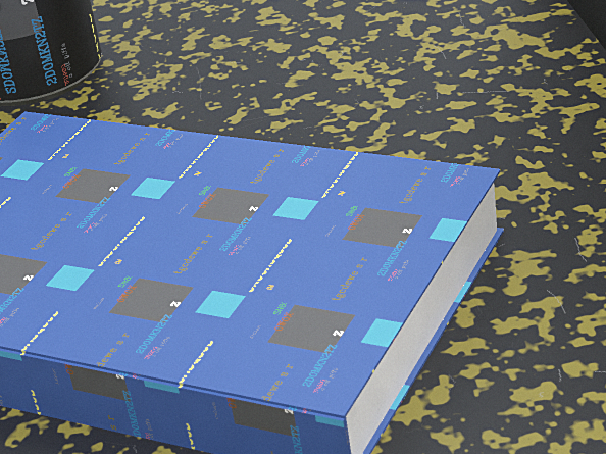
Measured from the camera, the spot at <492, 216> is 530mm away.
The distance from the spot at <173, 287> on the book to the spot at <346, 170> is 82mm.
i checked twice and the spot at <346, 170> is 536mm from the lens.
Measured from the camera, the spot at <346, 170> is 536mm away.
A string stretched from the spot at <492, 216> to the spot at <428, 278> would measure 62mm.
